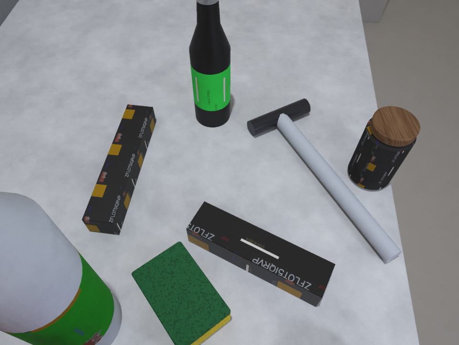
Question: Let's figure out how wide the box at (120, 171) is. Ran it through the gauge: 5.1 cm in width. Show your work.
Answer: Actual size ≈ 5.1 cm, as given
There's nothing to calculate: the width is 5.1 cm.
